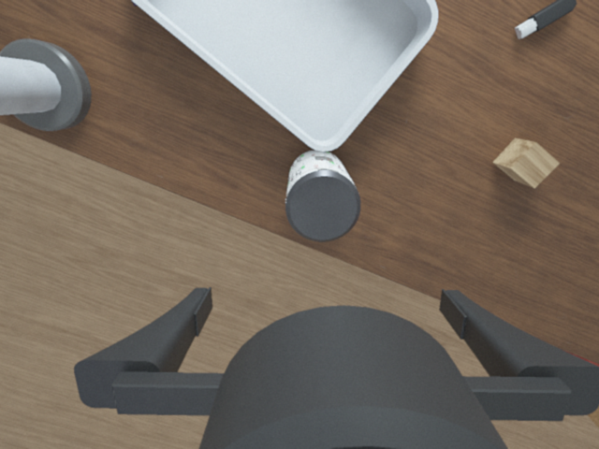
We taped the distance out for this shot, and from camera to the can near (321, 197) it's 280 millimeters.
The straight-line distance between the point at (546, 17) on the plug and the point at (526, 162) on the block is 136 millimeters.
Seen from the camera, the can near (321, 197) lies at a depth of 280 millimeters.
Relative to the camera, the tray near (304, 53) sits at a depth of 345 millimeters.
